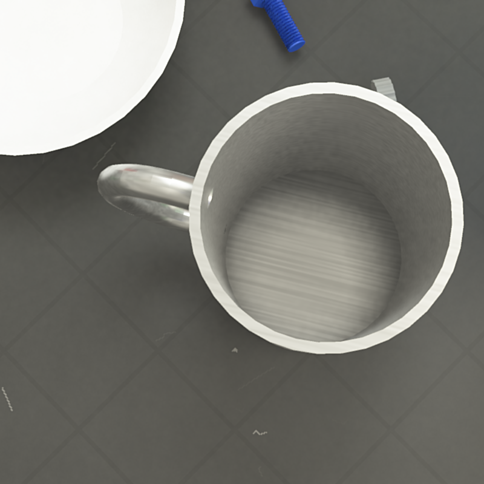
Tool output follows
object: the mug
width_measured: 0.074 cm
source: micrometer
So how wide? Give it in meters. 0.074 cm can't be right. It looks like about 0.074 metres.
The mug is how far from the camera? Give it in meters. Looks like 0.342 metres.
